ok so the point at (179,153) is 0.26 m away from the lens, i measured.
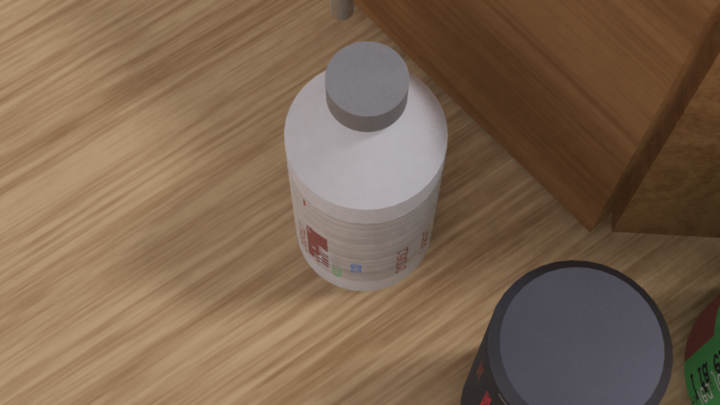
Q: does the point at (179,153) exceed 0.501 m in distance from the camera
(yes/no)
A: No.
